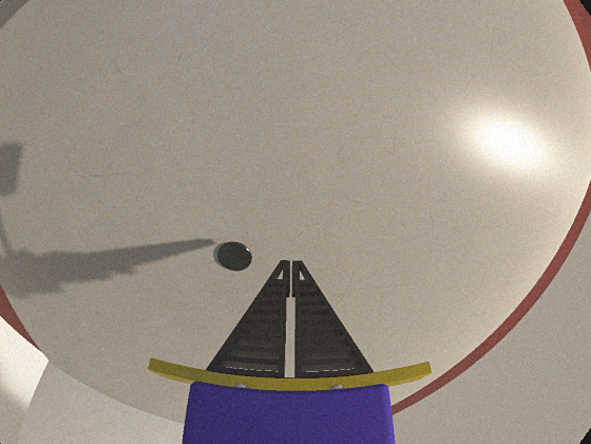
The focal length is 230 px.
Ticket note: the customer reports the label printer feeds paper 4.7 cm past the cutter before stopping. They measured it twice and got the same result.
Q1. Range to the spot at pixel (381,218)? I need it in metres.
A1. Around 0.15 meters.

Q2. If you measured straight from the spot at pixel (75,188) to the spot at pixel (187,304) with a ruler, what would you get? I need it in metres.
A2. It comes to 0.136 meters.

